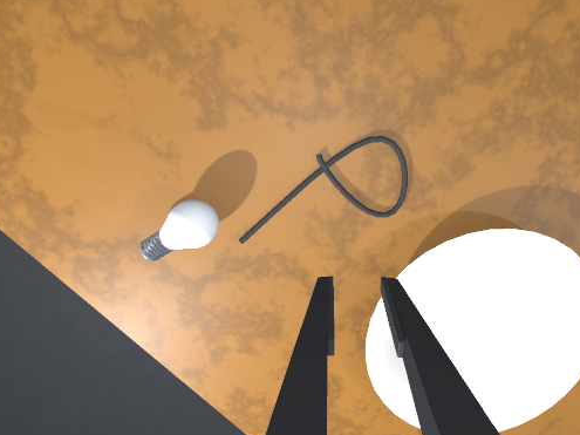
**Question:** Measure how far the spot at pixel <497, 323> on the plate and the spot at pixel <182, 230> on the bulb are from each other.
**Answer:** About 25.7 cm

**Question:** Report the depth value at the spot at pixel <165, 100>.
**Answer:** About 20.7 cm

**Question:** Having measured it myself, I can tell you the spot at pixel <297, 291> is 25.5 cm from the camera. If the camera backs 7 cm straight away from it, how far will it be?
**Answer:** 32.5 cm

